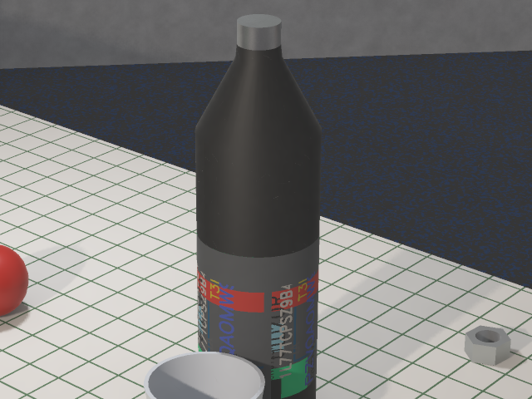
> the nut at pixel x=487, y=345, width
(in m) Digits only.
0.036
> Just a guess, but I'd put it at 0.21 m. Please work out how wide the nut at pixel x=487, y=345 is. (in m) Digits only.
0.036
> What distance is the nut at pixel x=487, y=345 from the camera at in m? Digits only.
1.237
